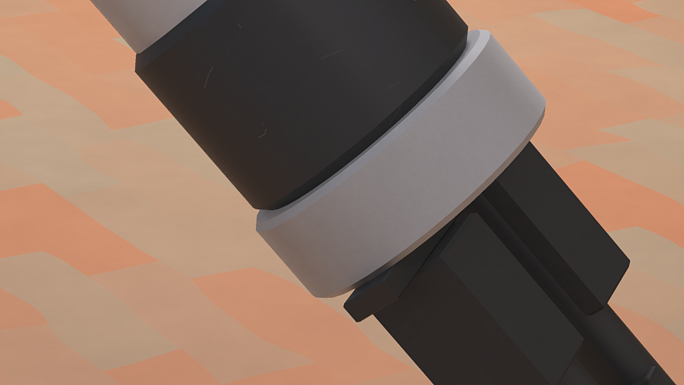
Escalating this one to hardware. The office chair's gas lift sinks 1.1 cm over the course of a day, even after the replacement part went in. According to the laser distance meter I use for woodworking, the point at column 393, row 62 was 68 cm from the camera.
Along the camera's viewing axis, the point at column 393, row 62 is 68 cm out.
